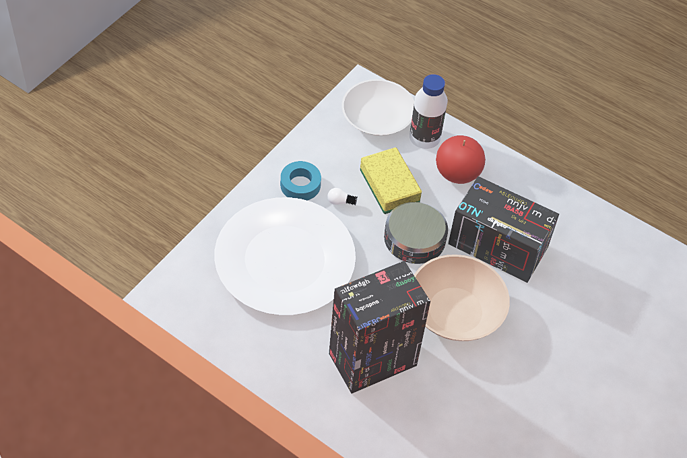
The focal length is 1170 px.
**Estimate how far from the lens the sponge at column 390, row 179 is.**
165 cm

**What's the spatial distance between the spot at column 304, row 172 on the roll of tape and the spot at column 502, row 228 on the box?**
30 cm

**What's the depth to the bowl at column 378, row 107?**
176 cm

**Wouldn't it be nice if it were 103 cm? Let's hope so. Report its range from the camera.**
176 cm

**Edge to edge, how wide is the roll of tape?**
6 cm

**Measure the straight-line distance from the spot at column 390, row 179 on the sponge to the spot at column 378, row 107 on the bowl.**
16 cm

